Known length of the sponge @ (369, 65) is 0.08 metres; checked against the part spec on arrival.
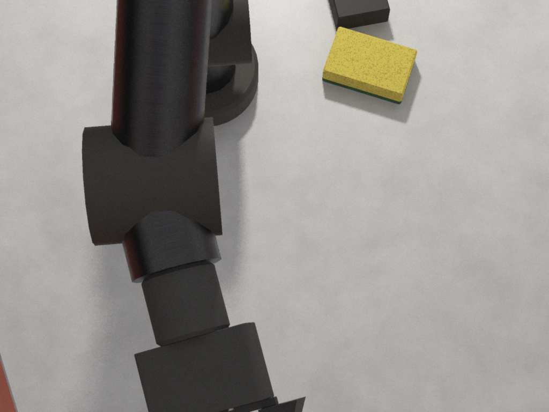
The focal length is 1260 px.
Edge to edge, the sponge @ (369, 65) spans 0.05 metres.
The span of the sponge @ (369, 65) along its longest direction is 0.08 metres.
